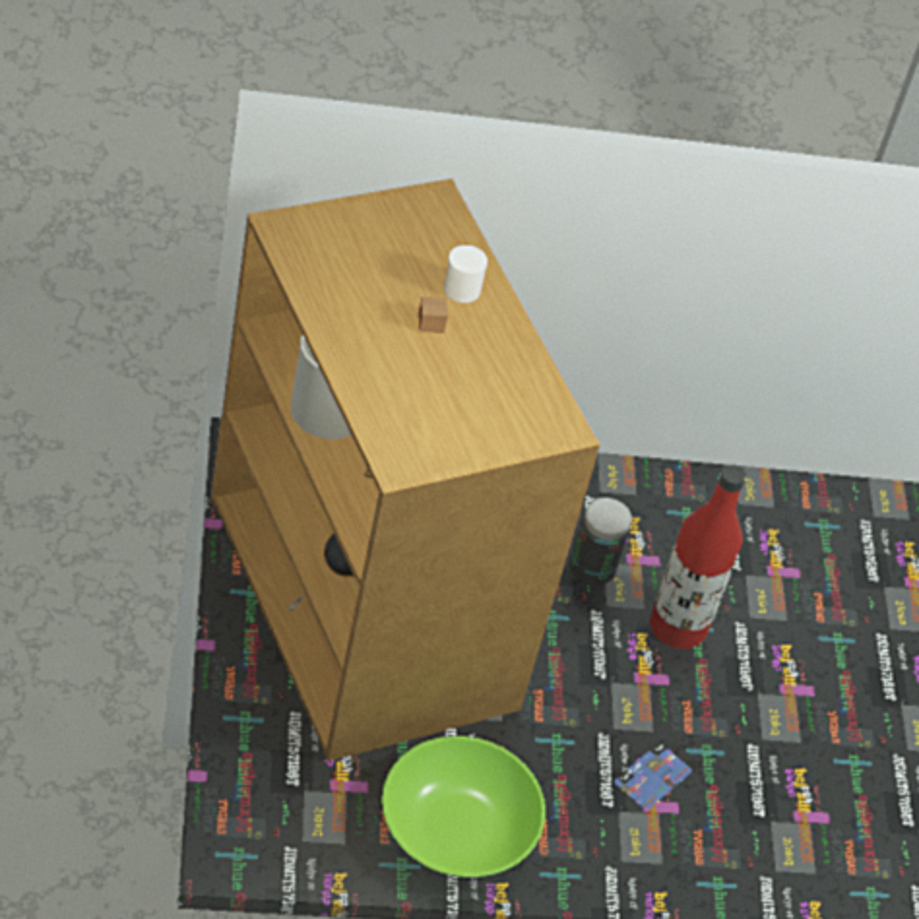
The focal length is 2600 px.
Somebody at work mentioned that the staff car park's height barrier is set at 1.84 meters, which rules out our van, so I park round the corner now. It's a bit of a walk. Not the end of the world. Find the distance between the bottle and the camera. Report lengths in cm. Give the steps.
Real span ≈ 7.3 cm
Opposite edges: (674, 544), (731, 565)
Apparent span = sqrt((731 - 674)^2 + (565 - 544)^2) = 61 px
Depth = focal length * real span / apparent span = 2600 * 7.3 / 61 = 311.1 cm
